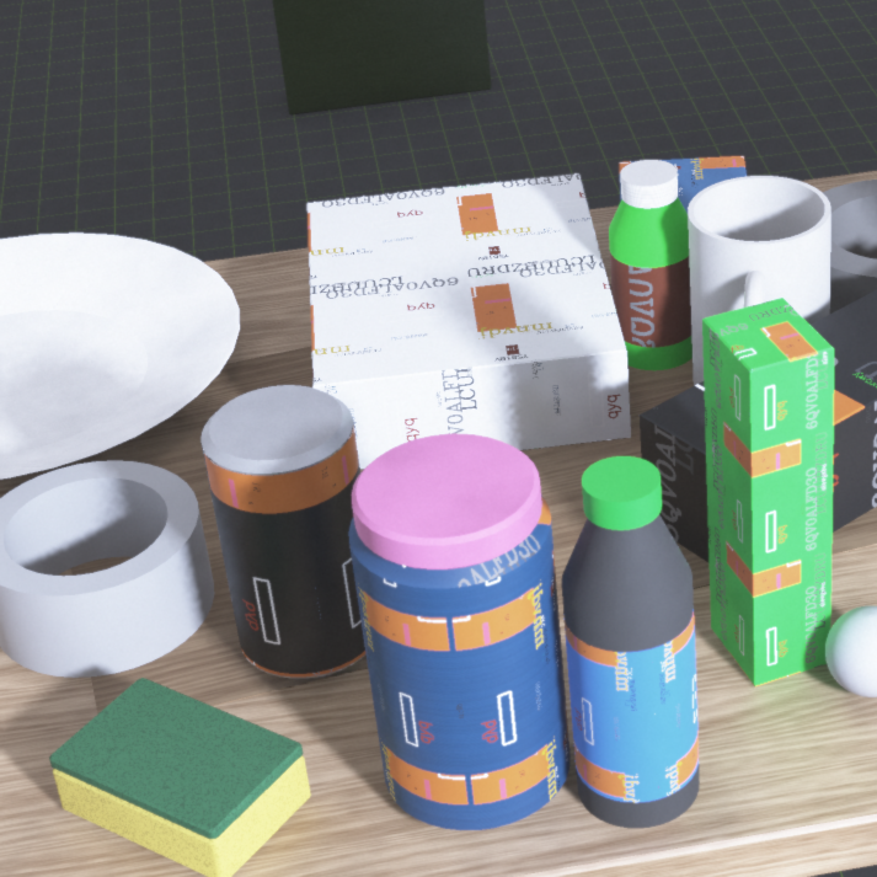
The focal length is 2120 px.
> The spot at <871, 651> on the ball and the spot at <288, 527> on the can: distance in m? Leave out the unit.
0.256
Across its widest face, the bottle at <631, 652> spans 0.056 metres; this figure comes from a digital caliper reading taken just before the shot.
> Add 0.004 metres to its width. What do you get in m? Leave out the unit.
0.06
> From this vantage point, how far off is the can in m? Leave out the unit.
1
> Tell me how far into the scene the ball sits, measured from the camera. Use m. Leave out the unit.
1
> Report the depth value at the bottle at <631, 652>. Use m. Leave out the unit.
0.903
